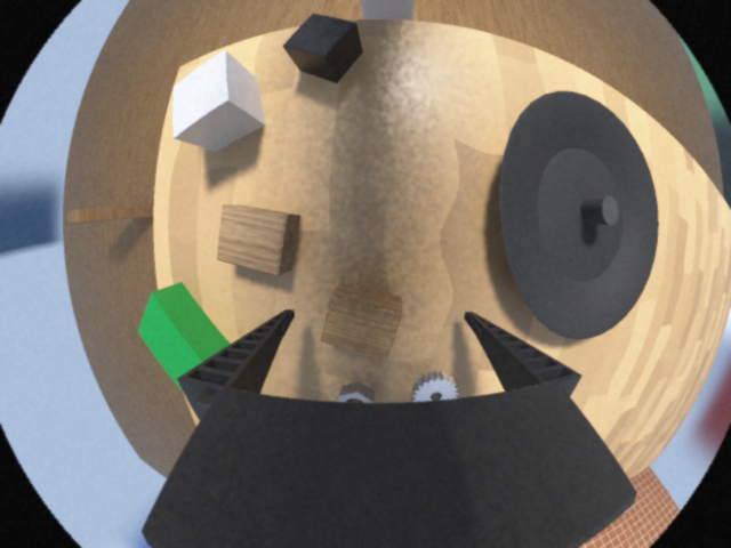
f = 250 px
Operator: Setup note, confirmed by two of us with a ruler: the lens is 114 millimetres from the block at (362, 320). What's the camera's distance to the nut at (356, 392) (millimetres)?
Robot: 142 millimetres.
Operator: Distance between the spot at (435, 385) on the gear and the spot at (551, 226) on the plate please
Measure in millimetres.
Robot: 121 millimetres.
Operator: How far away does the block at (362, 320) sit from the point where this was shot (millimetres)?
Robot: 114 millimetres.
